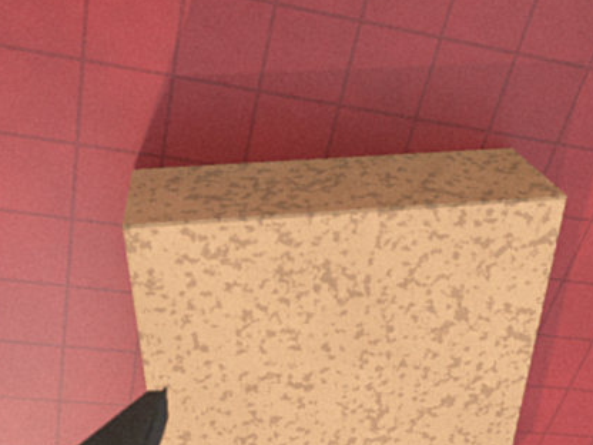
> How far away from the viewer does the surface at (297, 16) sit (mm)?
192 mm
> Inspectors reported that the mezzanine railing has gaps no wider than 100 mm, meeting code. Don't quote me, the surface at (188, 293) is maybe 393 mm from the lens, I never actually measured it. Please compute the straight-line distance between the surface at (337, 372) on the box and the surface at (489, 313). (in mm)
50 mm
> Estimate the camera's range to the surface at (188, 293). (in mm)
184 mm
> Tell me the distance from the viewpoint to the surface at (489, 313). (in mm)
202 mm
